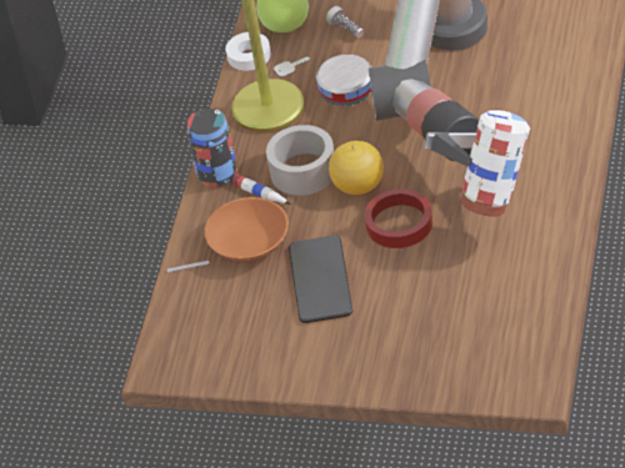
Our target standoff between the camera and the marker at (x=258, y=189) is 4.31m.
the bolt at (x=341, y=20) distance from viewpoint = 3.97m
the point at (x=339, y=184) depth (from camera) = 3.7m
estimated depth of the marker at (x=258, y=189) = 3.74m
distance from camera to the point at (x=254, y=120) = 3.85m
